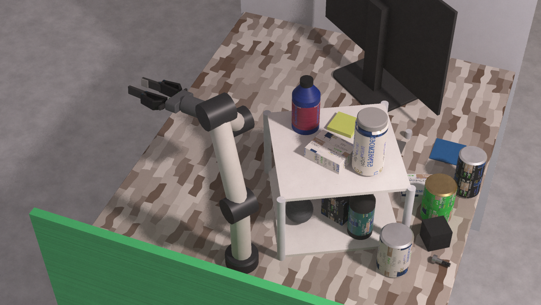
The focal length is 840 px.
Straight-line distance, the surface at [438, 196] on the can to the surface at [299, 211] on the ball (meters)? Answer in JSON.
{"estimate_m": 0.32}
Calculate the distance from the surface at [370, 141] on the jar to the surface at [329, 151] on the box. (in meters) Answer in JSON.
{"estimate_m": 0.12}
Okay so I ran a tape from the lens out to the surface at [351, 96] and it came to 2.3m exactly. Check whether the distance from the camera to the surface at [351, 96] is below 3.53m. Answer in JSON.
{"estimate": true}
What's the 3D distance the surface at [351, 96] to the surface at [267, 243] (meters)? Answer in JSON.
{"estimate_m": 0.57}
